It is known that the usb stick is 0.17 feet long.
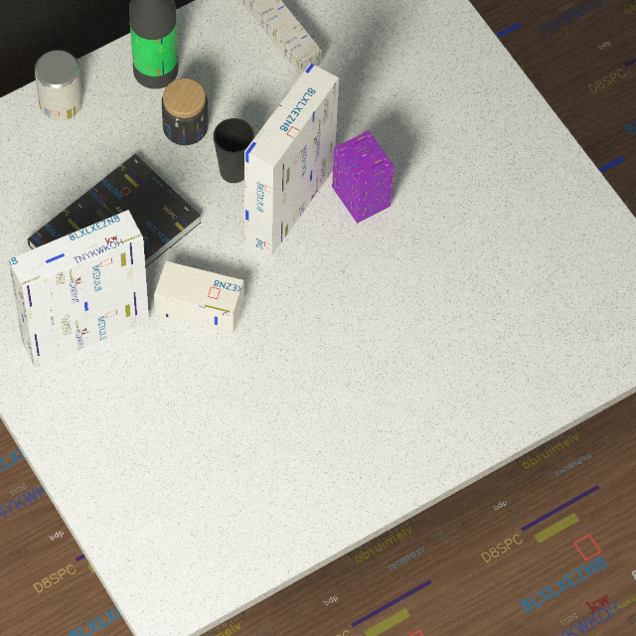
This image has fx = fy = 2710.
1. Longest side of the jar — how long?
0.4 feet
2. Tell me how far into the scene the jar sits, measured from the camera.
14.4 feet
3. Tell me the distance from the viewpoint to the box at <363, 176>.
14.1 feet
